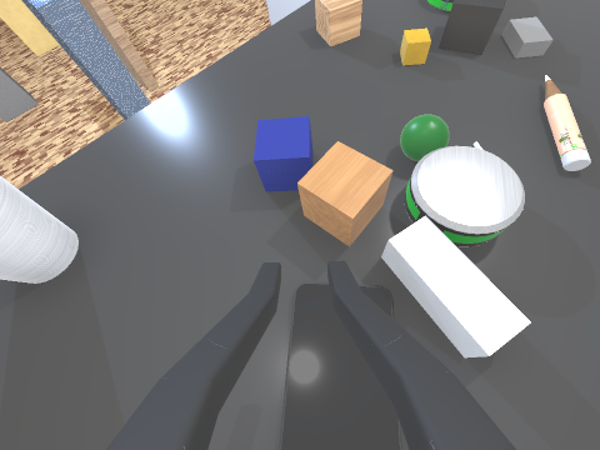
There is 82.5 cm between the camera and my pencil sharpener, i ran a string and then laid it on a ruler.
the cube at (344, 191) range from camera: 20.7 cm
